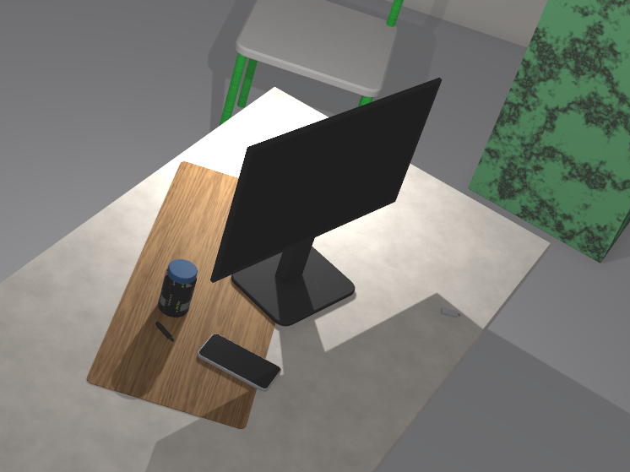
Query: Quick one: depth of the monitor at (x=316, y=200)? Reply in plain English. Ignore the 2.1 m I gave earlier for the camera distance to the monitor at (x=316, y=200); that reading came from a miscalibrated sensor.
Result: The monitor at (x=316, y=200) sits 2.45 m from the camera.
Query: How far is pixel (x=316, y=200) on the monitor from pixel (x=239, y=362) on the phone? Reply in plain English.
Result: The 3D distance between pixel (x=316, y=200) on the monitor and pixel (x=239, y=362) on the phone comes to 0.34 m.
